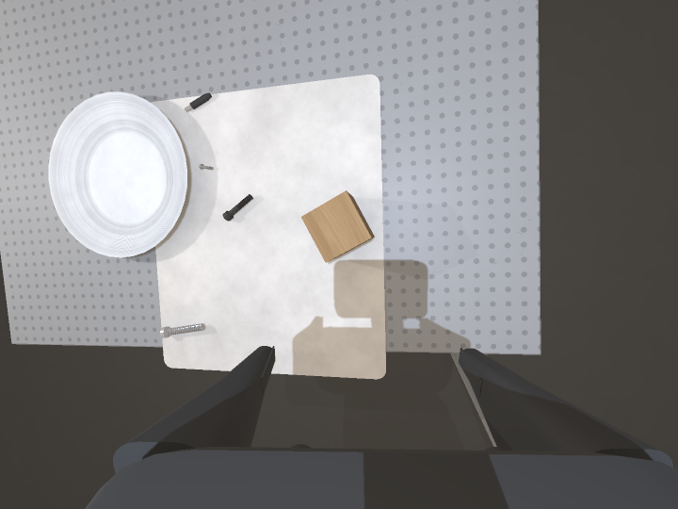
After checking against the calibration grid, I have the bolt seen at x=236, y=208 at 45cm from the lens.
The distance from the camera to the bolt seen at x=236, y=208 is 45cm.
